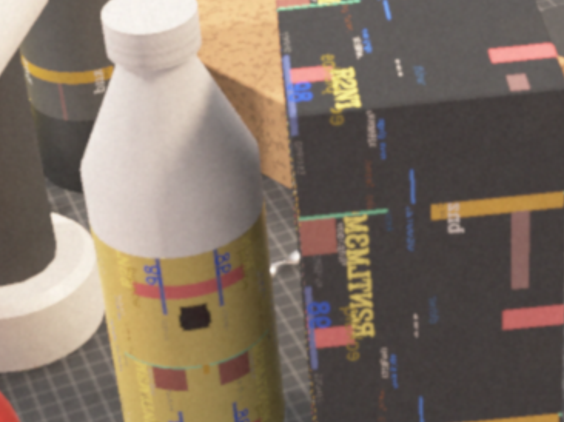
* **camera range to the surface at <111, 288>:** 56.9 centimeters
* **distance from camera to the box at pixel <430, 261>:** 50.9 centimeters
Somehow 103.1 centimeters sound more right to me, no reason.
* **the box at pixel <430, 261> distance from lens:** 50.9 centimeters
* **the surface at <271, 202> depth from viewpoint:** 76.2 centimeters
